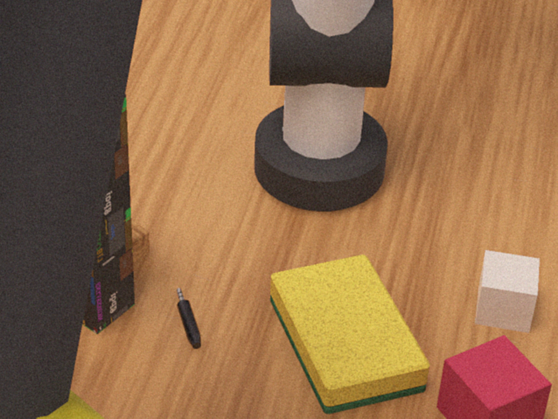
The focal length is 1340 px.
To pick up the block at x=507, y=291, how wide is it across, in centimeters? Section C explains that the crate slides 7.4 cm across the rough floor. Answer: 3.5
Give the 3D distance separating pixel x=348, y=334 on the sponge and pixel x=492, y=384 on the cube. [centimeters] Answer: 9.5
